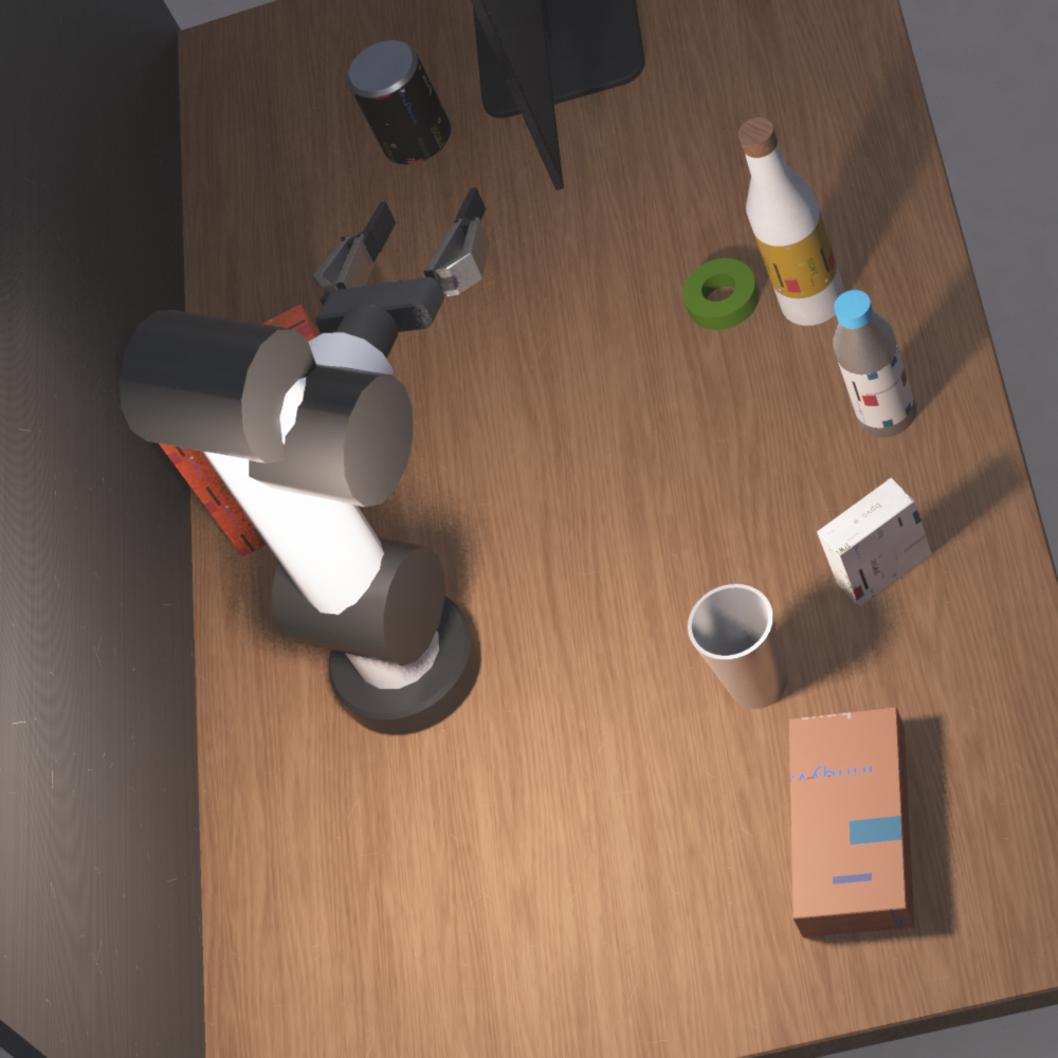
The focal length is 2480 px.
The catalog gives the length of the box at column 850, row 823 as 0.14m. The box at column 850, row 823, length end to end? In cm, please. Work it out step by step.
Actual size = 14.0 cm (your figure)
So the length is 14.0 cm.
